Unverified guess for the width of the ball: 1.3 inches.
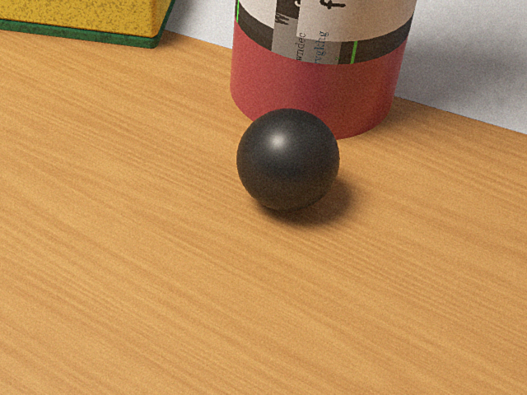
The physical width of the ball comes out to 1.5 inches.
